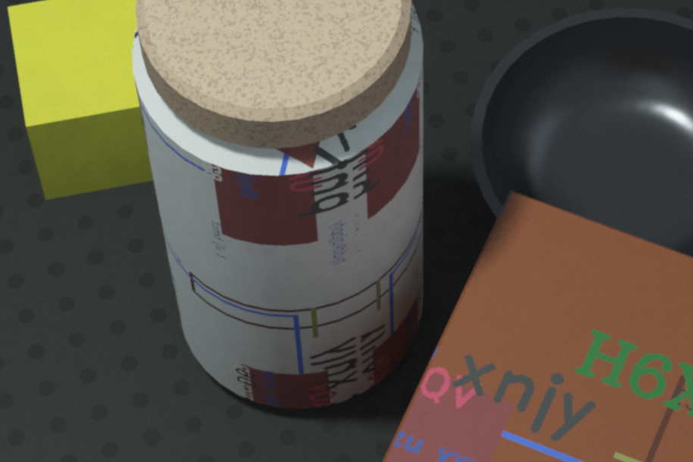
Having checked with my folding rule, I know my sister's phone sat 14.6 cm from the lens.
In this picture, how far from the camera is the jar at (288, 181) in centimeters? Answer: 53.2
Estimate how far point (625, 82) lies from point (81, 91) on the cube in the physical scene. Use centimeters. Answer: 15.1
